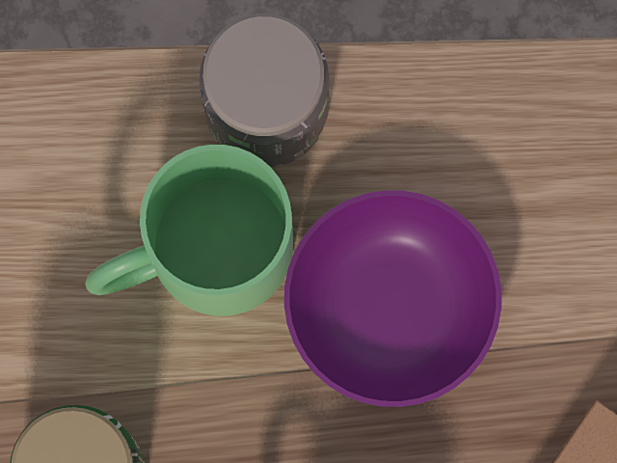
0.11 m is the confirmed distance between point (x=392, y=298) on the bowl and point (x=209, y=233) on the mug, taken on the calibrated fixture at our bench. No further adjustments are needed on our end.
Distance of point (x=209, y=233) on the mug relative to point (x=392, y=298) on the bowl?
0.11 m
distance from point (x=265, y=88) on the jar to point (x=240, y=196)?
about 0.11 m
